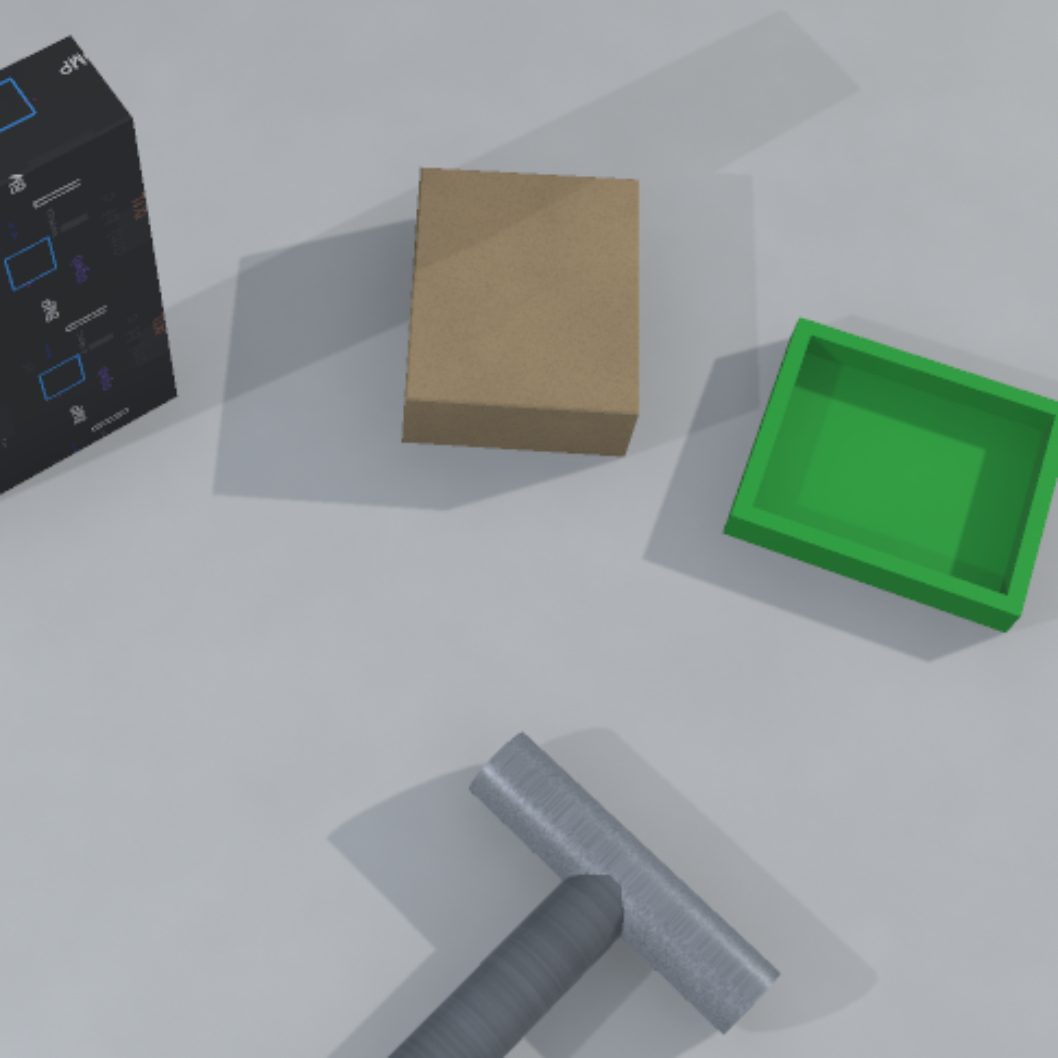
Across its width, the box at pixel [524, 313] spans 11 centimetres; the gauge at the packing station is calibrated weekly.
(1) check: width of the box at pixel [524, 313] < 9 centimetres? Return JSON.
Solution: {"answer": false}
